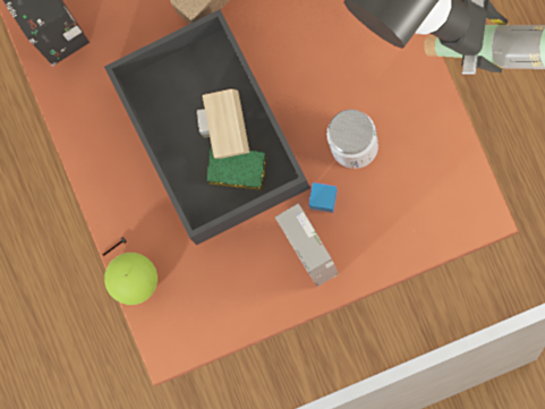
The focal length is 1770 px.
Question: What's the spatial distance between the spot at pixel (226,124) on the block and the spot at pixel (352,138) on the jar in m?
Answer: about 0.2 meters

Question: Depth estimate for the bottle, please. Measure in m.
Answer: about 2.44 meters

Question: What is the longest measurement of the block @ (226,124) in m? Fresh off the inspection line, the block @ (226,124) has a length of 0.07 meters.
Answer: 0.07 meters

